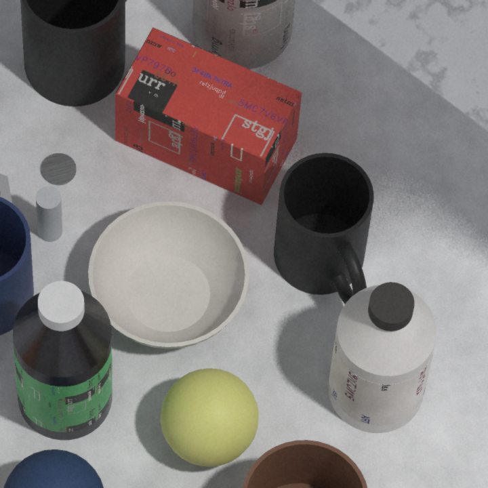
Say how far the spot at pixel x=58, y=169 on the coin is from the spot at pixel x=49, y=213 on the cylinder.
0.07 metres
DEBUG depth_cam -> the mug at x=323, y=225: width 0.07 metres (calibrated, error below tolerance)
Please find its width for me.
0.07 metres
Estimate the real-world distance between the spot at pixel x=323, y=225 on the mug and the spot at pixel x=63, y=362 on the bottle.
0.29 metres
